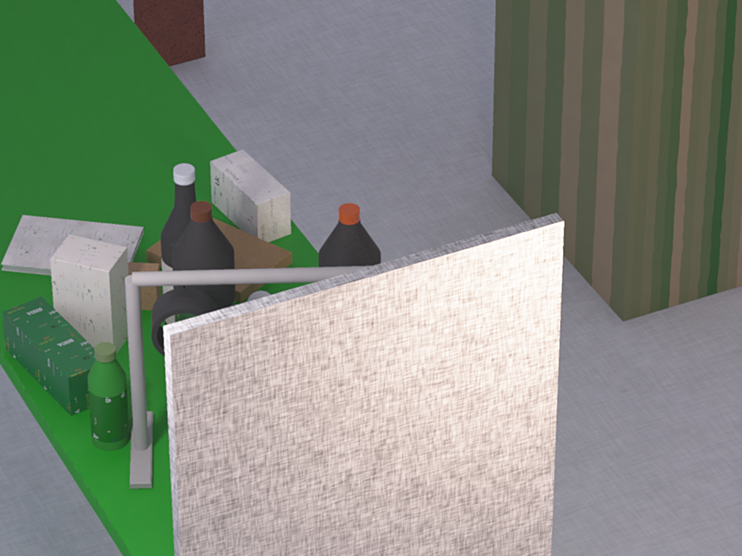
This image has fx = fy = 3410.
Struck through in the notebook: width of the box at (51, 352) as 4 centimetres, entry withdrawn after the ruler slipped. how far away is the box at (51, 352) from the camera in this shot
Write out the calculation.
Real size ≈ 9.5 cm
Edge pixels: (30, 374), (76, 330)
Apparent size = √((76 − 30)² + (374 − 330)²) = 64 px
Depth = focal length × real size ÷ apparent size = 3410 × 9.5 ÷ 64 = 506.2 cm
